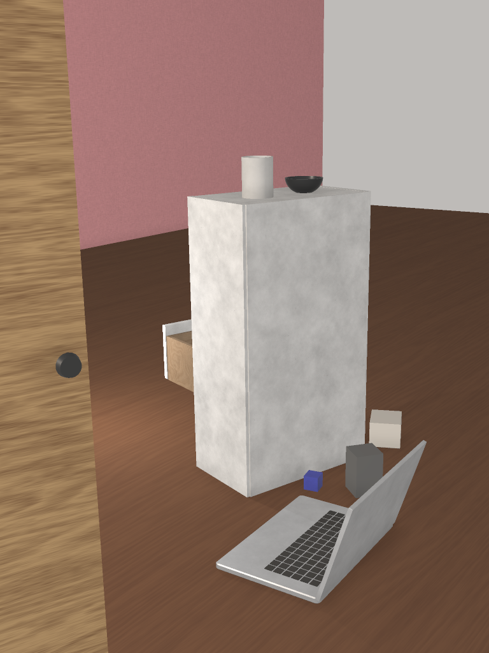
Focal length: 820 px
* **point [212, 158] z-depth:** 19 feet
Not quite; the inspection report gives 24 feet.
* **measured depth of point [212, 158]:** 24 feet
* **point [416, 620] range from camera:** 6 feet
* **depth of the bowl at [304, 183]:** 8 feet
